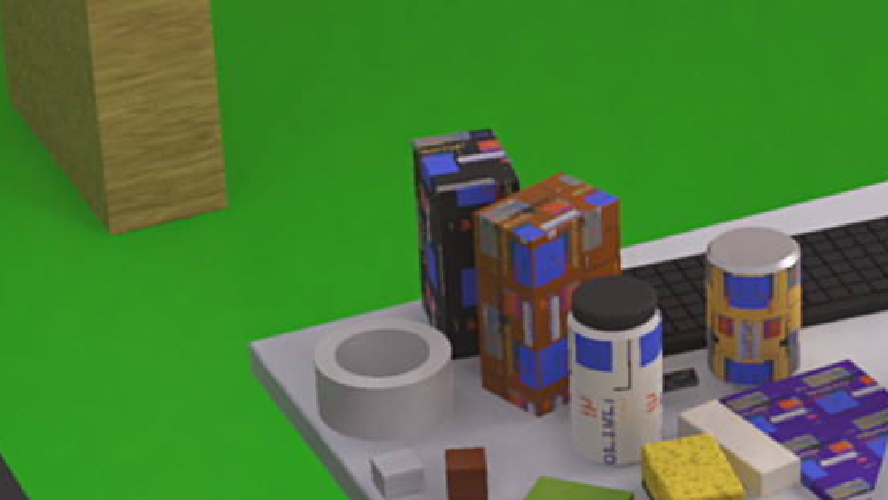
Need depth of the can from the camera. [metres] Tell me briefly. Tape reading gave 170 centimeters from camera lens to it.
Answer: Depth: 1.7m.
